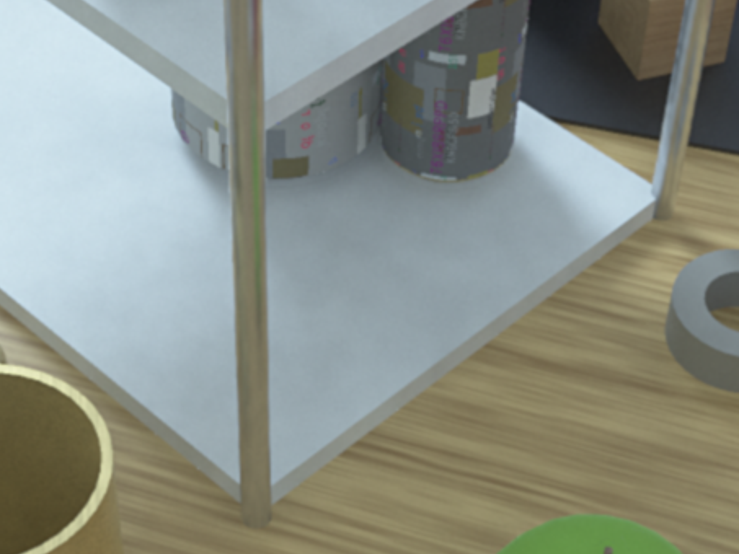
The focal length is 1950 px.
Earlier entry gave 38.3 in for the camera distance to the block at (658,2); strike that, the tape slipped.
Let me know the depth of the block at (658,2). Roughly 31.2 in.
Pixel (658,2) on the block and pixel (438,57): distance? Roughly 5 in.
